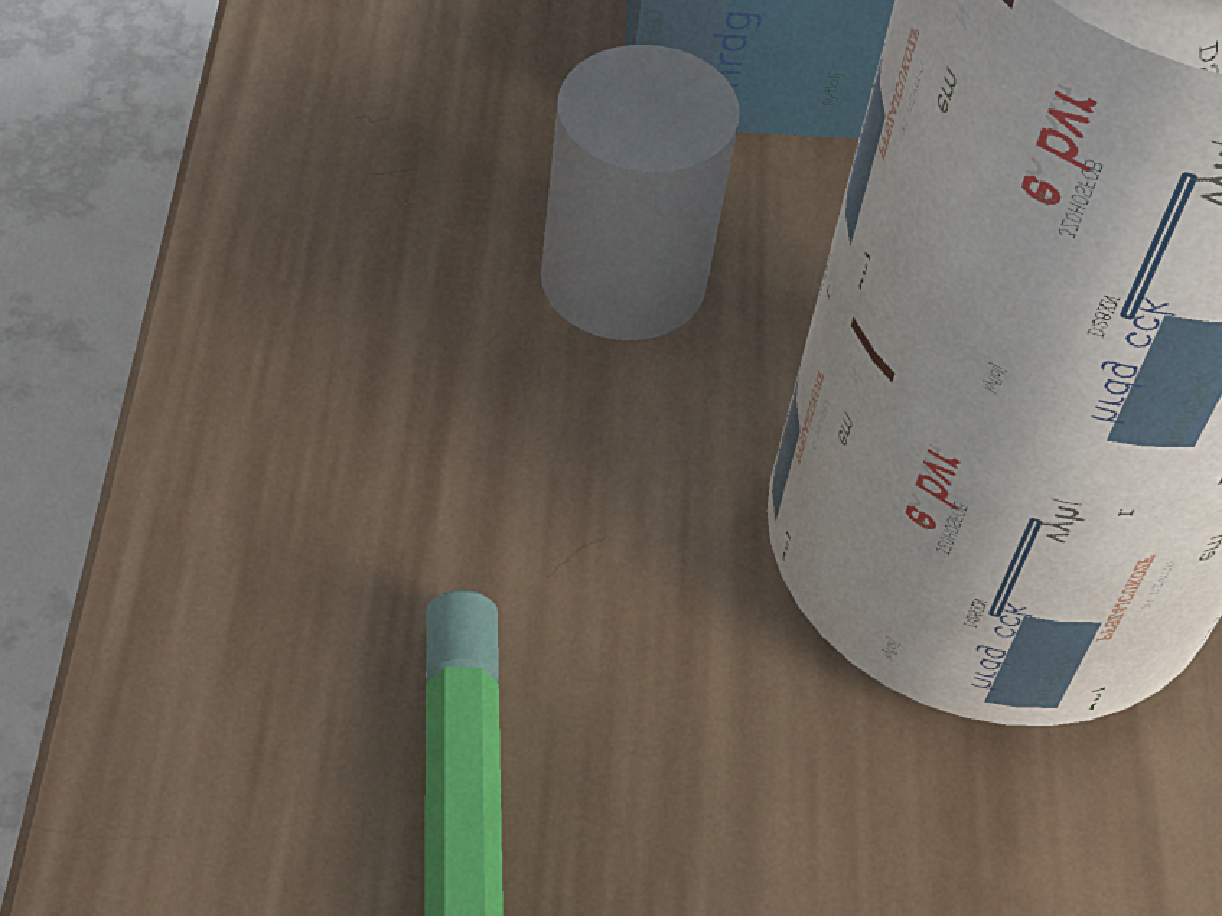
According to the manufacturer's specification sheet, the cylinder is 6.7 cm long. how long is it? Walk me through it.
Real span = 6.7 cm (as stated)
Answer: 6.7 cm
